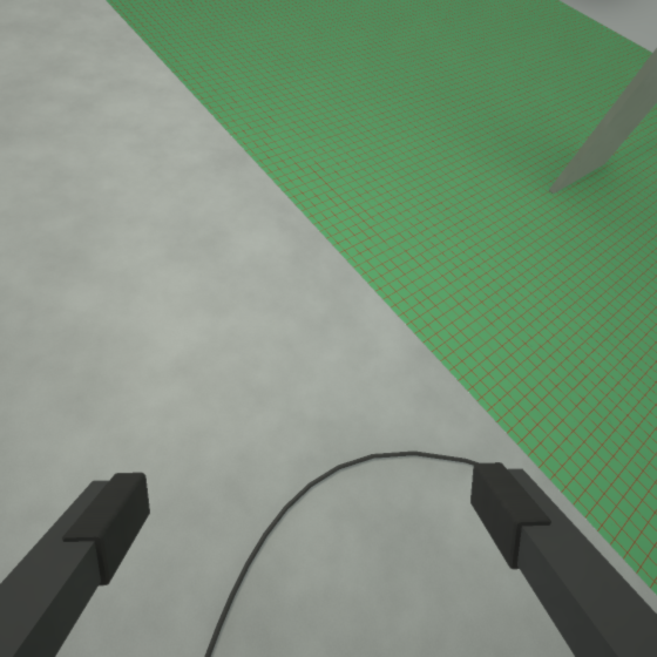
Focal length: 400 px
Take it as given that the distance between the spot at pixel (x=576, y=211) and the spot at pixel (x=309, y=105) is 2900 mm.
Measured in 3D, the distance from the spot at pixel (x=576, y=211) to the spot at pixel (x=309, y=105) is 2900 mm.
